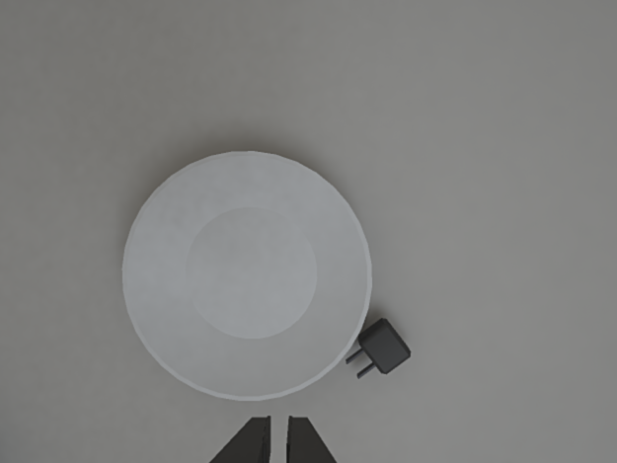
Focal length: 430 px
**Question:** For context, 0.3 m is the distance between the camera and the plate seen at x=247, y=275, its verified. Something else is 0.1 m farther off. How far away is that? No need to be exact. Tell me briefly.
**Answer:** It works out to 0.4 m.

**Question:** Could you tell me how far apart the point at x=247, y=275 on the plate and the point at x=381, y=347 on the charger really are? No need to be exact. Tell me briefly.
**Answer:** 0.1 m

